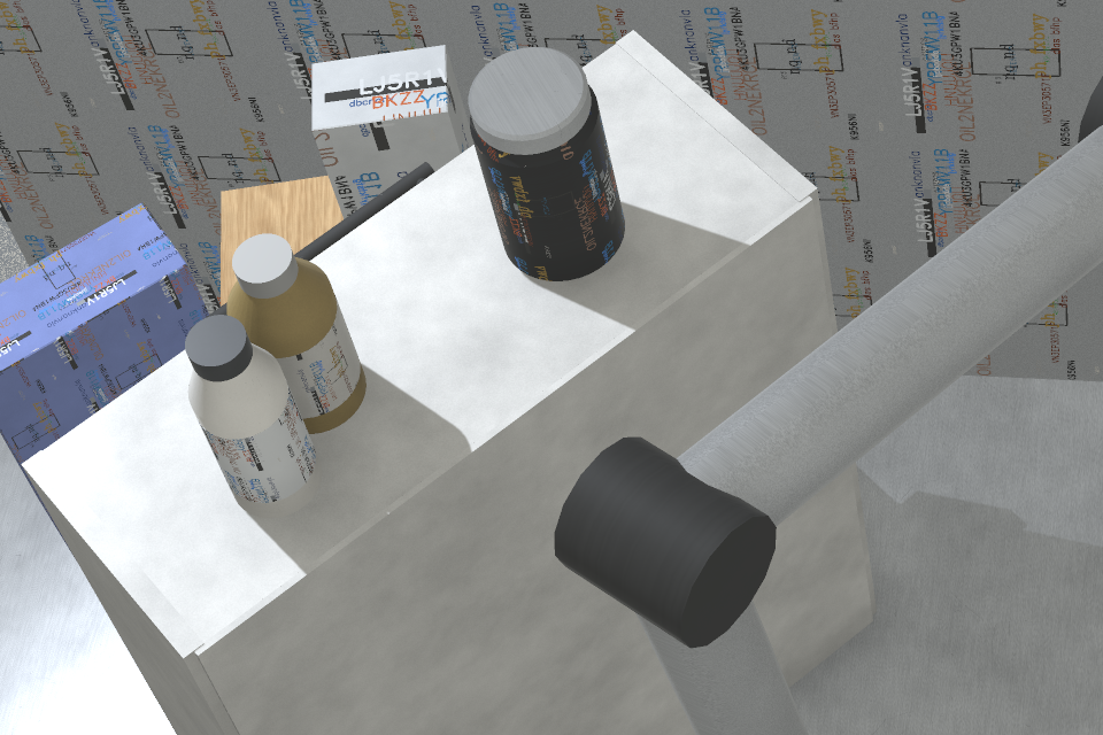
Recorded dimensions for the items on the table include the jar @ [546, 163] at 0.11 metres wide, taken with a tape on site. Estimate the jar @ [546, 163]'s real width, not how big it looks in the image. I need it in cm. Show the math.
Actual size = 11.0 cm, as given
There's nothing to calculate: the width is 11.0 cm.
